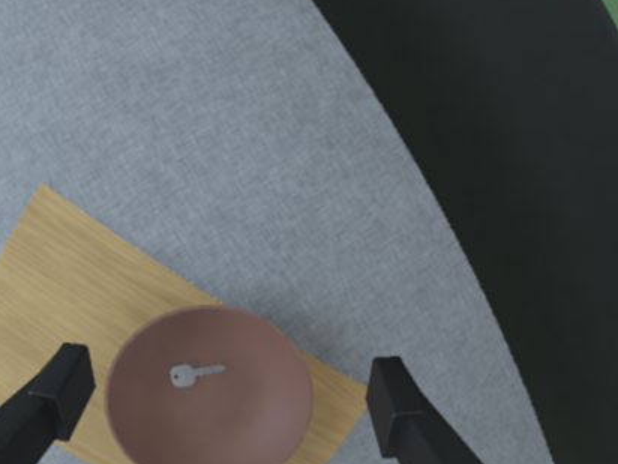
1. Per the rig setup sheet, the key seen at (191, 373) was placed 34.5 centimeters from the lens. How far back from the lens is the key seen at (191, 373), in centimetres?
34.5 centimeters.
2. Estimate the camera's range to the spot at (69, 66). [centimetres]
32.1 centimeters.
